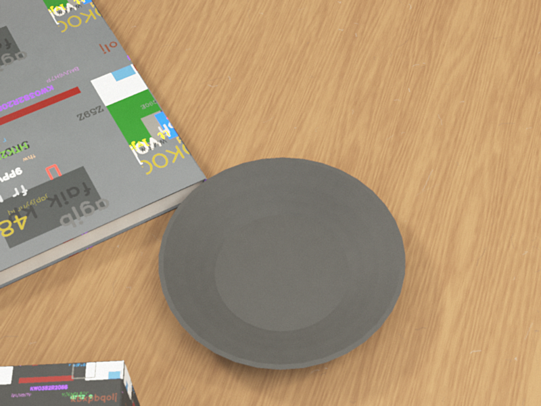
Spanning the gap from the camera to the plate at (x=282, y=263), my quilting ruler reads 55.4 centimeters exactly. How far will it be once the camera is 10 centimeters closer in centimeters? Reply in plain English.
That comes to 45.4 centimeters.
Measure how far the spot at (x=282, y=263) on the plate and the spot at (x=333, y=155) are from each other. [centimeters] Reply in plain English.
The Euclidean distance from the spot at (x=282, y=263) on the plate to the spot at (x=333, y=155) measures 9.4 centimeters.
